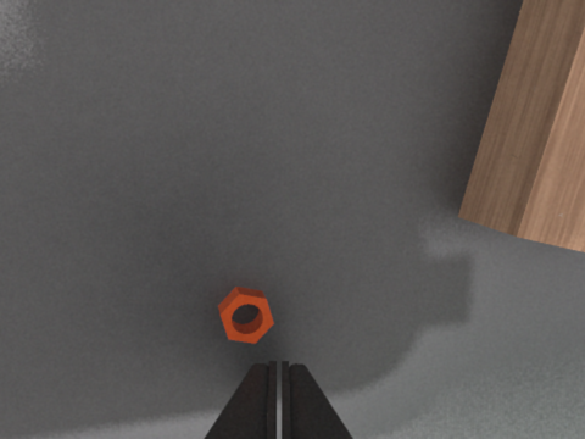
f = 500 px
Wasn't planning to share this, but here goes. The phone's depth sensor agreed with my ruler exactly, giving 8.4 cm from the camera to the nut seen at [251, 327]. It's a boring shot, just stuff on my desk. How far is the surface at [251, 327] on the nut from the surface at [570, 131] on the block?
Roughly 5.7 cm.
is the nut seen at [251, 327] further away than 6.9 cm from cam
Yes.
